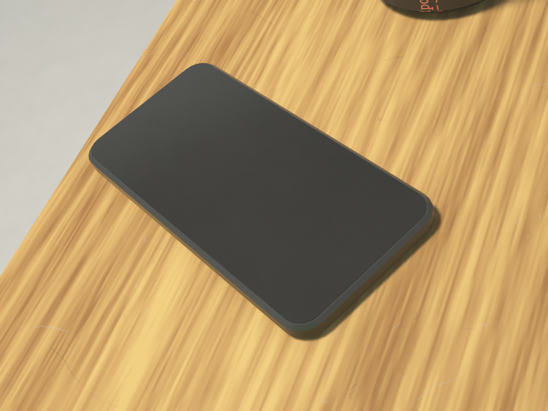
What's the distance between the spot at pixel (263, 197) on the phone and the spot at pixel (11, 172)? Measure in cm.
111.3
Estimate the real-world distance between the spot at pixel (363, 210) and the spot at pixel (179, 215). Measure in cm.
7.4
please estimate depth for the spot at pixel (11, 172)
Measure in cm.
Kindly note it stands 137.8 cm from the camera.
137.8
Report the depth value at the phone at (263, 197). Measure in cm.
34.1
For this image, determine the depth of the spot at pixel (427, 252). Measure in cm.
31.5
